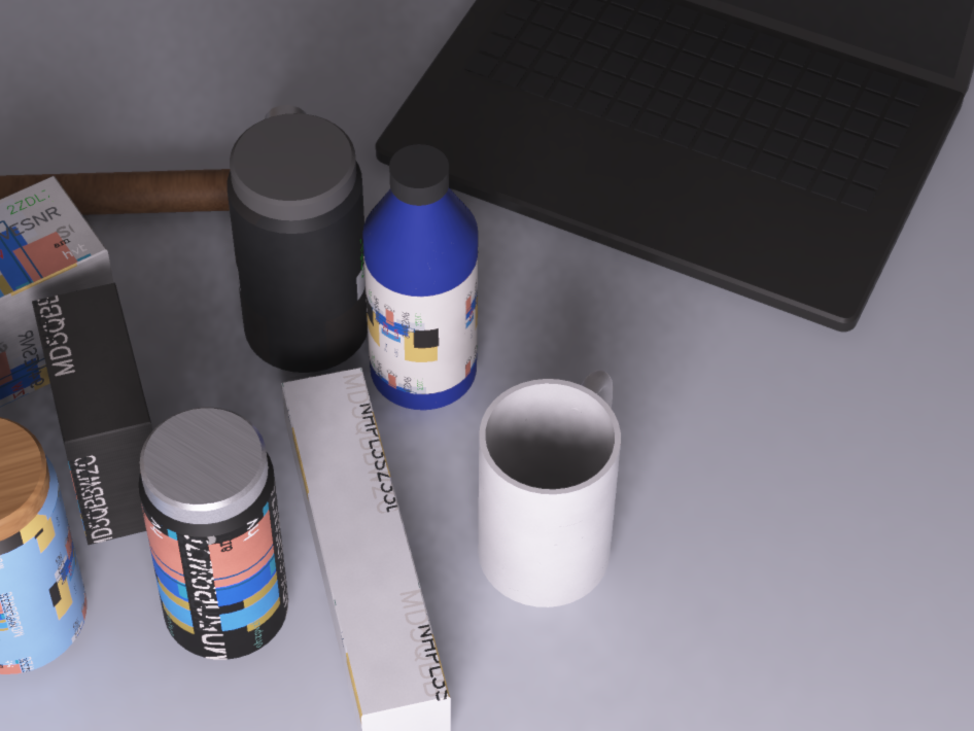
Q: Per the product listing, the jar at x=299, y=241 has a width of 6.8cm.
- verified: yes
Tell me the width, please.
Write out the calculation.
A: Physical size ≈ 6.8 cm (as stated)
No estimate is needed, so the answer is 6.8 cm.
